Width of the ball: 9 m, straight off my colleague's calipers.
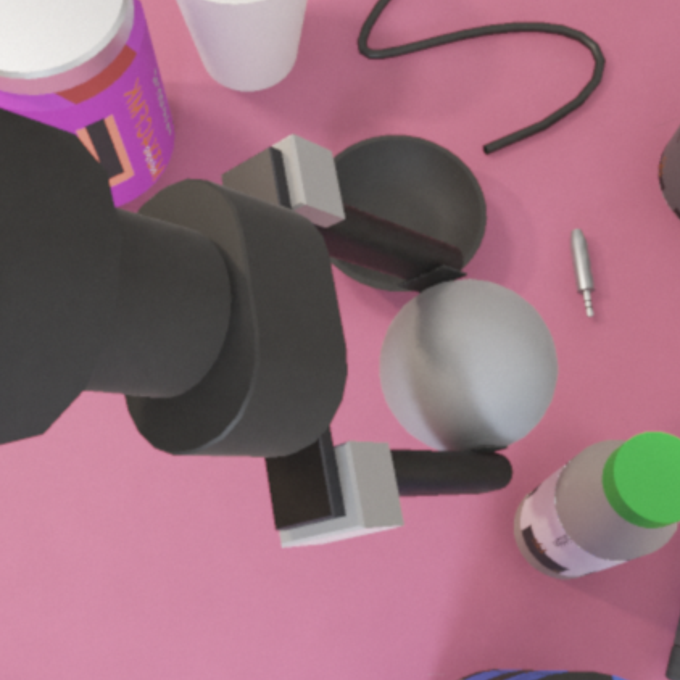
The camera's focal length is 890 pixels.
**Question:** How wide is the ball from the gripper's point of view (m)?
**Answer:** 9 m can't be right. It looks like about 0.063 m.

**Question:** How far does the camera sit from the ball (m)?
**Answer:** approx. 0.306 m

